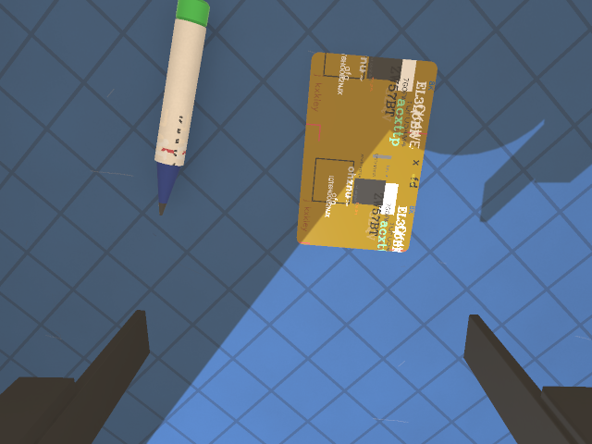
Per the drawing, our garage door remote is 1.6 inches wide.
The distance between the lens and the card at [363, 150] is 7.2 inches.
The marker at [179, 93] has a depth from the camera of 6.5 inches.
